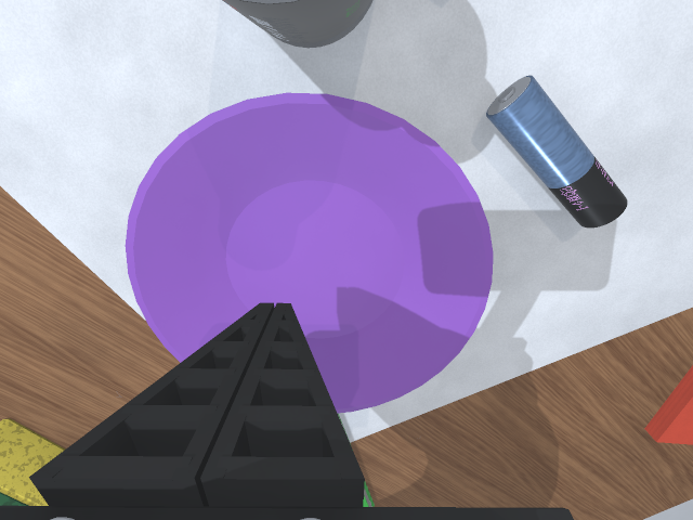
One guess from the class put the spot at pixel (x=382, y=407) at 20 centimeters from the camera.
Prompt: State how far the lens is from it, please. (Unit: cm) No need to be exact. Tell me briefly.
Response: Depth: 21 centimeters.

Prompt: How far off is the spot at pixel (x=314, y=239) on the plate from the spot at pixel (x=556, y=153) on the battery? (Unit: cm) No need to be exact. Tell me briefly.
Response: Estimated: 10 centimeters.

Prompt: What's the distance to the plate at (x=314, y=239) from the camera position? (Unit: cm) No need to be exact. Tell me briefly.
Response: 15 centimeters or so.

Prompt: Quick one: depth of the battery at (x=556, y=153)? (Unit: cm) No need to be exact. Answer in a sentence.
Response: It's 12 centimeters away.

